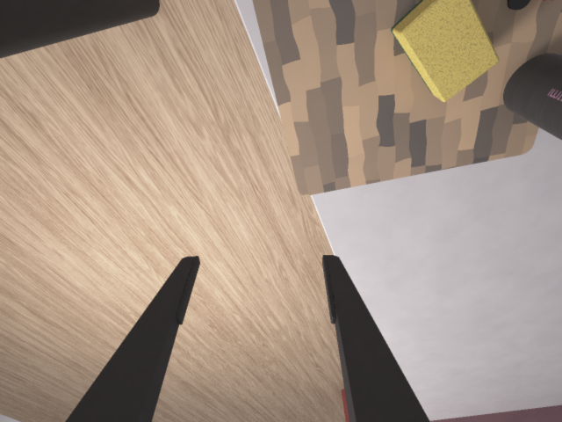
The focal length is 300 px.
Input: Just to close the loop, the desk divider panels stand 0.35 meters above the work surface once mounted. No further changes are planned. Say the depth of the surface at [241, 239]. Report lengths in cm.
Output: around 169.3 cm
